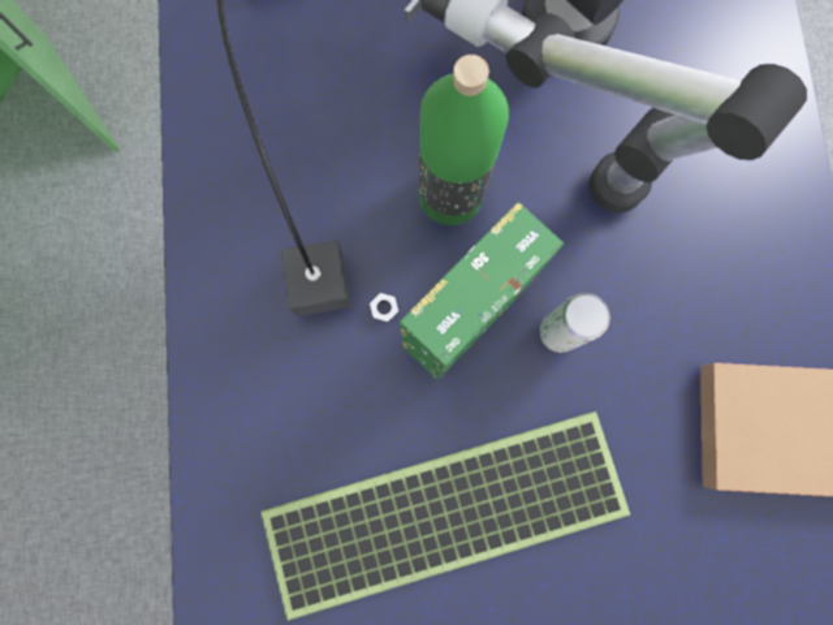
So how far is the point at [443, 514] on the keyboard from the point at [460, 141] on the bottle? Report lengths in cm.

44.6 centimeters

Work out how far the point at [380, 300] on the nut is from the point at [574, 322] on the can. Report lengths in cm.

25.3 centimeters

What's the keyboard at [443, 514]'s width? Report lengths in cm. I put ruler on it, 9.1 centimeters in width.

9.1 centimeters

